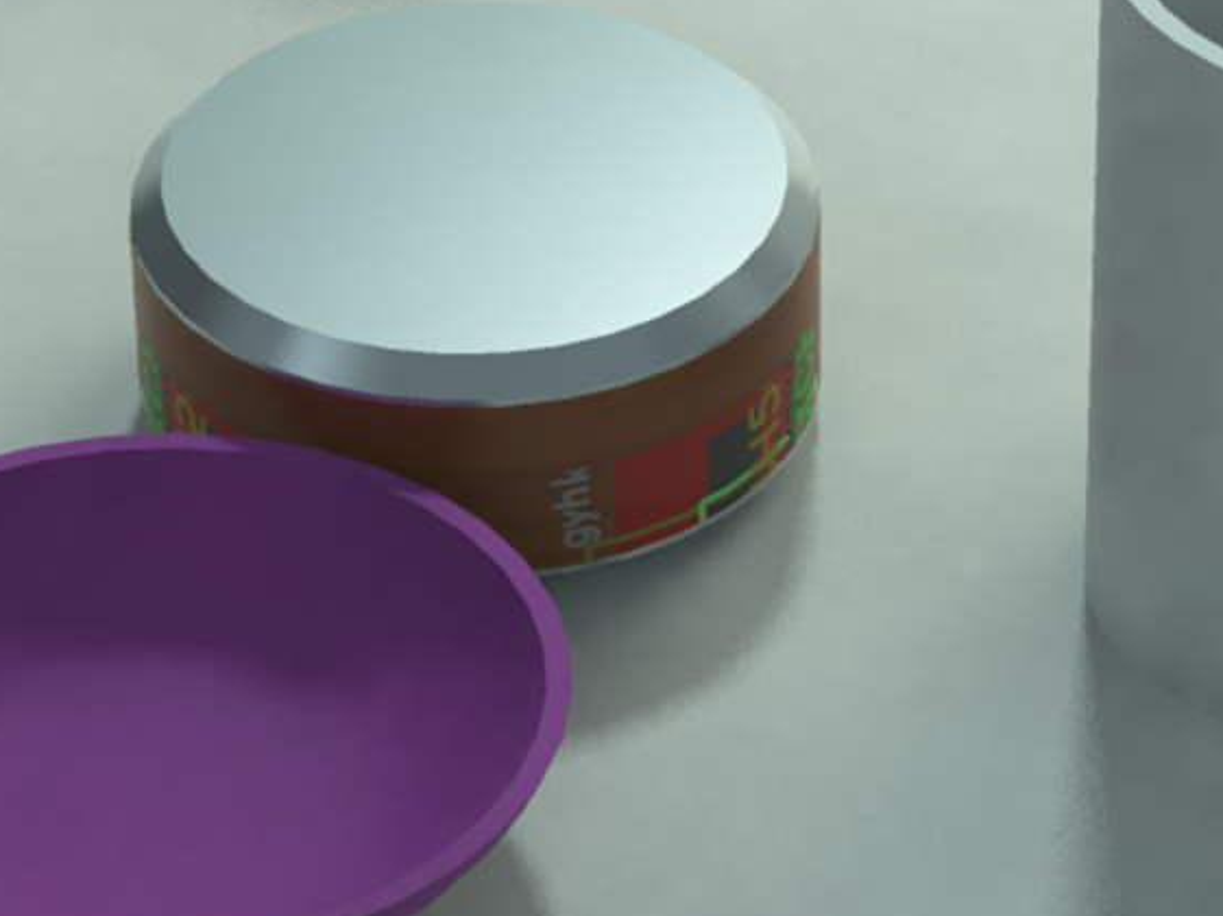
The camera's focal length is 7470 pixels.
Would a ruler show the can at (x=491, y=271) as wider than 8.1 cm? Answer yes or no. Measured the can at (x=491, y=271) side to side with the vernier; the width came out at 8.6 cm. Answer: Yes.
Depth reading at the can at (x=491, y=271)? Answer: ~88.7 cm.
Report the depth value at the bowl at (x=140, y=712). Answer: ~86.6 cm.
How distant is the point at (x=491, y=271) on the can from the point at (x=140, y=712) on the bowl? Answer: ~6.8 cm.
